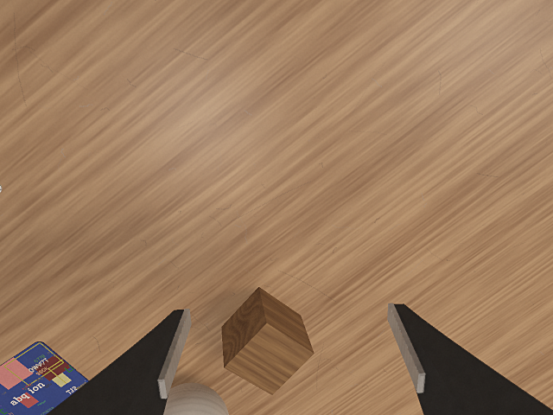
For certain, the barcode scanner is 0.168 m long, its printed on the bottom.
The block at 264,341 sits 0.194 m from the camera.
